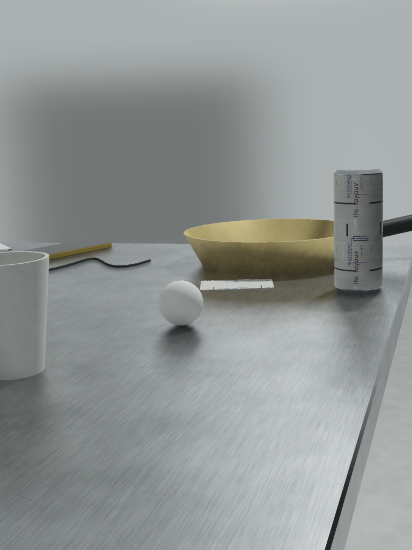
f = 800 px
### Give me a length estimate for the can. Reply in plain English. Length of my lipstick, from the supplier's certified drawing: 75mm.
Along its longest axis, the can measures 135mm.

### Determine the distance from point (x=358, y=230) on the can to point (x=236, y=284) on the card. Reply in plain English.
In the real scene, point (x=358, y=230) on the can and point (x=236, y=284) on the card are separated by 166mm, point to point.

